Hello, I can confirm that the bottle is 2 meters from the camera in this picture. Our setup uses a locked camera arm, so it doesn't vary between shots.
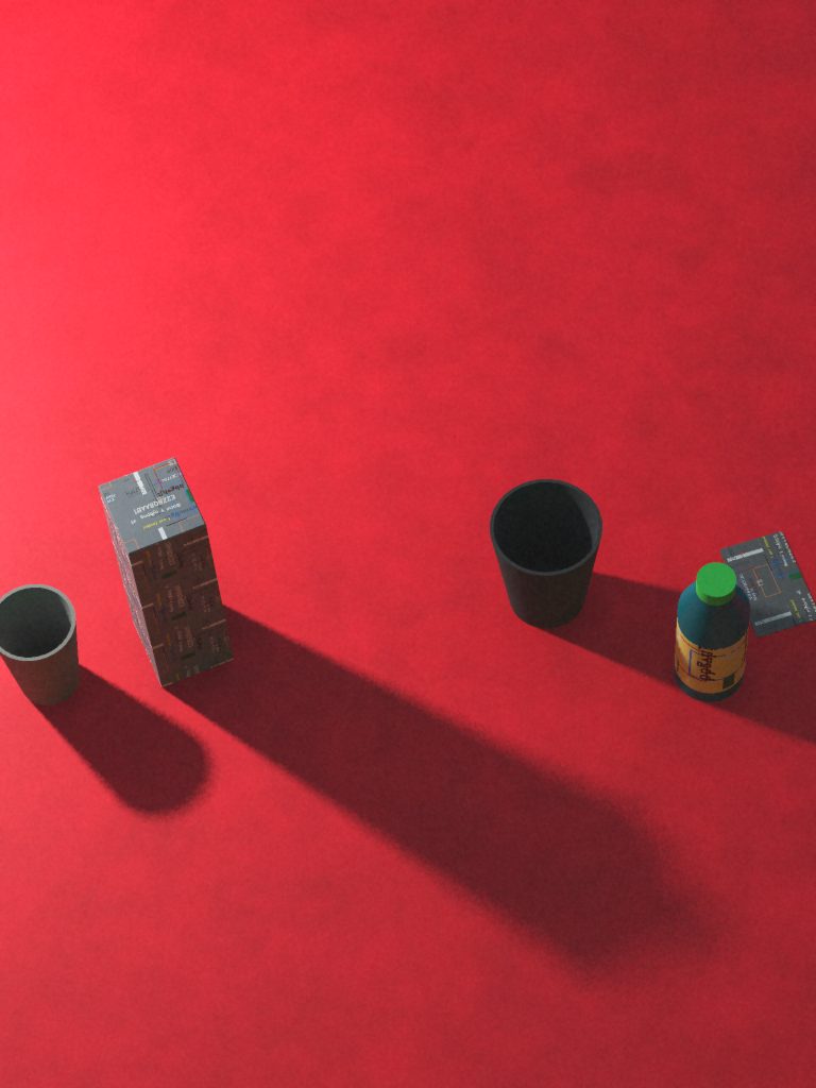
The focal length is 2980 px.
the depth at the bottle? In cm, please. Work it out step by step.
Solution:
Depth = 200.0 cm (as stated)
There's nothing to calculate: the depth is 200.0 cm.
